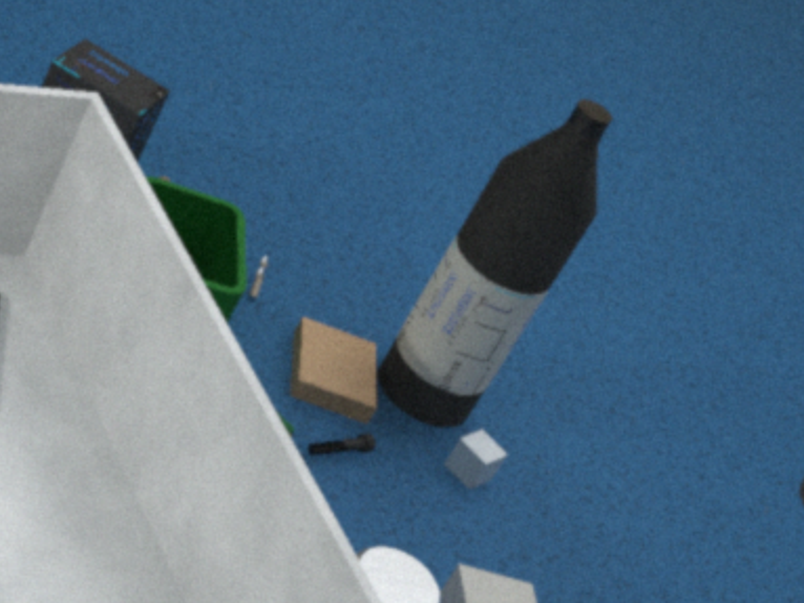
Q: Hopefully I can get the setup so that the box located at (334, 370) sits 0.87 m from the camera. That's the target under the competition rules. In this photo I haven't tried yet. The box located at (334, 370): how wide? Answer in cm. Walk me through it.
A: Depth ≈ 157.8 cm
Edge pixels: (292, 355), (375, 385)
Size in pixels = √((375 − 292)² + (385 − 355)²) = 88 px
Focal length ≈ 1870 px
True size = depth × size in pixels / focal length = 157.8 × 88 / 1870 = 7.4 cm
